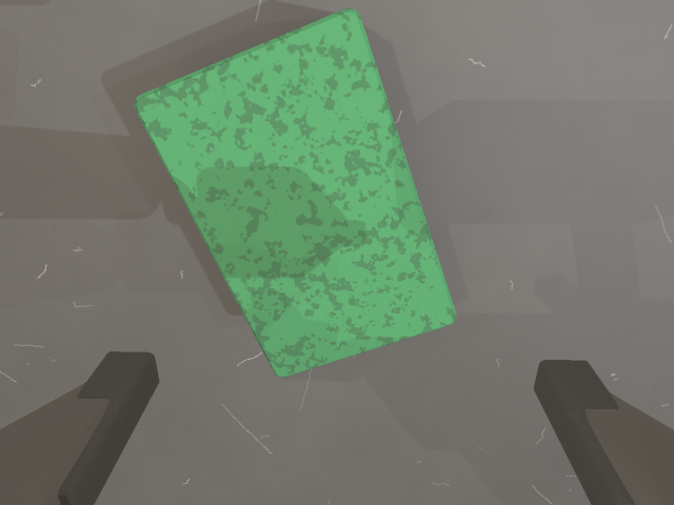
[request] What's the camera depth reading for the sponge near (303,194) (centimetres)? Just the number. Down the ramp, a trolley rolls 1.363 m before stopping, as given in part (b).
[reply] 14.3
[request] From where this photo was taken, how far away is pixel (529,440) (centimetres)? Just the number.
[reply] 23.6
